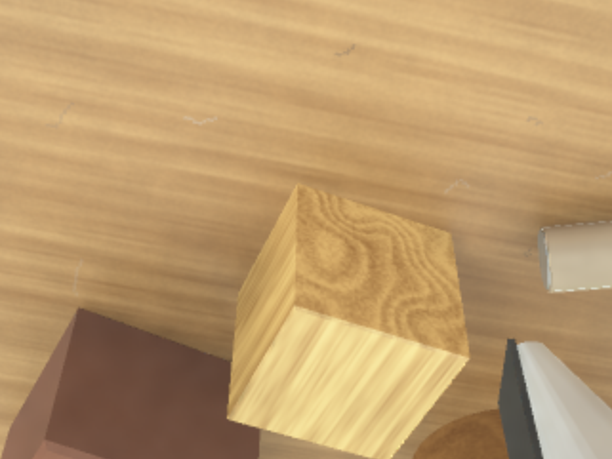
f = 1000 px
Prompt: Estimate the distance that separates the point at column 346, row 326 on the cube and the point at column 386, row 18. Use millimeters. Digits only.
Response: 43

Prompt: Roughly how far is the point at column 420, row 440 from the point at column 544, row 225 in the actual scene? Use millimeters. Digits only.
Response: 59

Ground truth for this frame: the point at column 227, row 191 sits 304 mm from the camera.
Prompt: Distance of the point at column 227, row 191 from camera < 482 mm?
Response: Yes.

